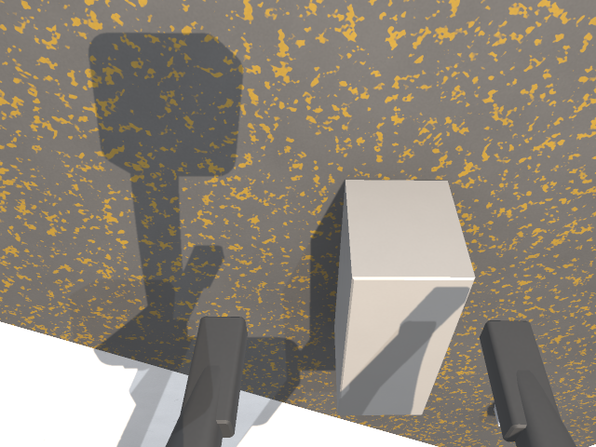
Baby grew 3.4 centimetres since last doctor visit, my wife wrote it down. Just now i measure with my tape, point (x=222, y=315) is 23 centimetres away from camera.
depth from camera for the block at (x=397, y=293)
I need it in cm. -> 14.5 centimetres
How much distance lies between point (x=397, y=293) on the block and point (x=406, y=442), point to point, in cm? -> 23.9 centimetres
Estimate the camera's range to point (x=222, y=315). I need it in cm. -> 23 centimetres
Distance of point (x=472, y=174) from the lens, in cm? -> 16.8 centimetres
